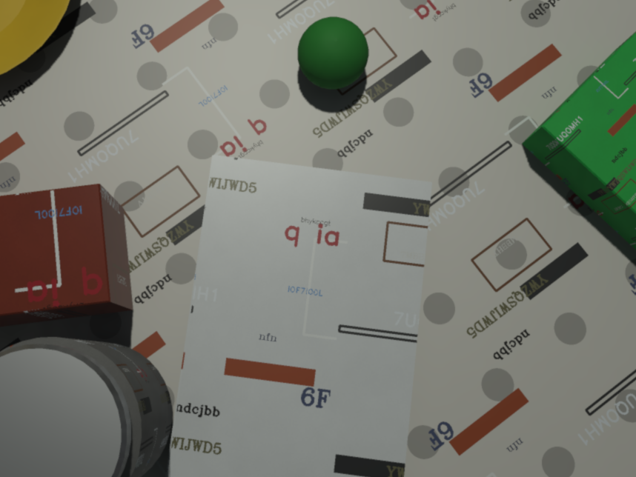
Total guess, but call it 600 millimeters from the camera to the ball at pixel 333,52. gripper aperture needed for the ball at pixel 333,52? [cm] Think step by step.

Distance ≈ 48.1 cm
Opposite edges: (297, 52), (368, 52)
Span in pixels = 368 − 297 = 71 px
Focal length ≈ 820 px
True span = distance × span in pixels / focal length = 48.1 × 71 / 820 = 4.2 cm
